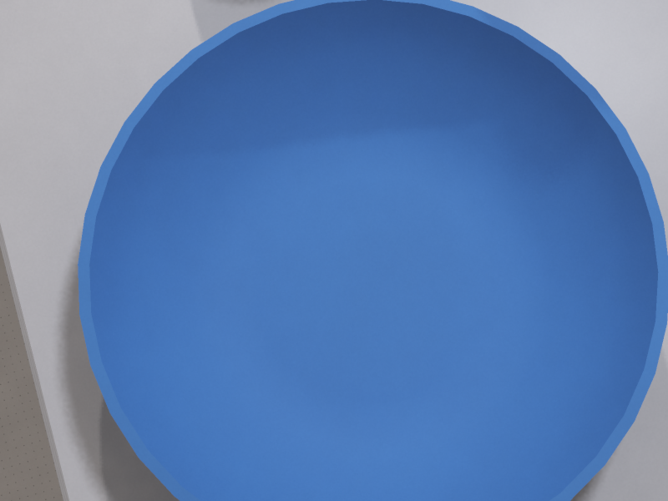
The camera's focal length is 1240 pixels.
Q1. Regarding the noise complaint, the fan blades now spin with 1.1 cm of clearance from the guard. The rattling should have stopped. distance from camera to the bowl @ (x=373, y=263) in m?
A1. About 0.346 meters

